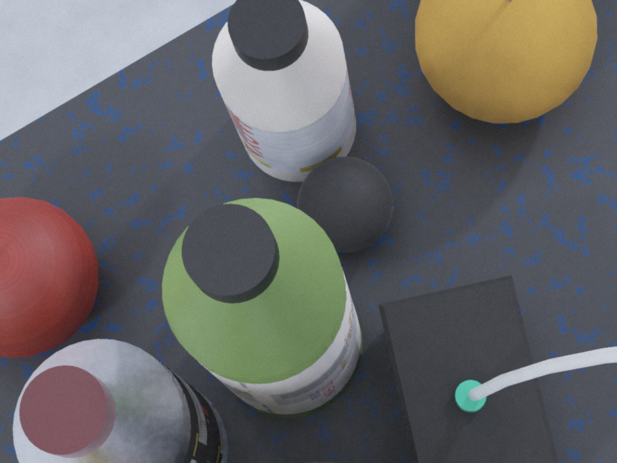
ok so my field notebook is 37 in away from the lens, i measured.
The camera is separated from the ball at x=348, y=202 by 23.1 in.
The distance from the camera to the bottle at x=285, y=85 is 21.1 in.
